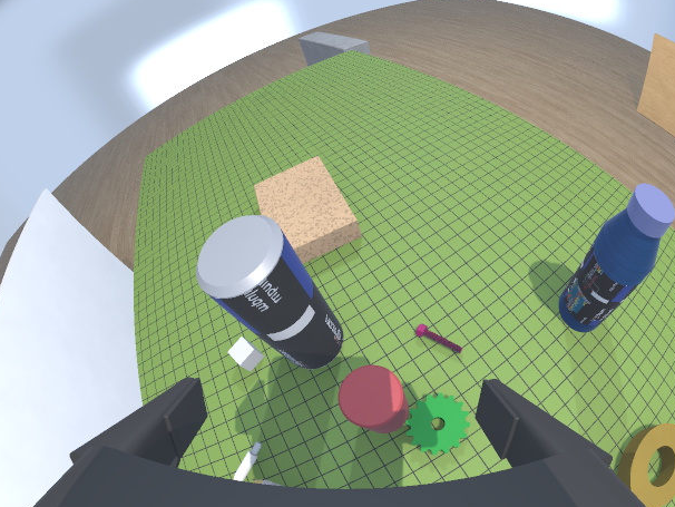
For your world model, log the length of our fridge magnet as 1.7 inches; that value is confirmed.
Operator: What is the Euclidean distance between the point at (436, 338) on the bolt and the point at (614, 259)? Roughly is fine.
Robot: As the crow flies, the point at (436, 338) on the bolt to the point at (614, 259) is 6 inches.
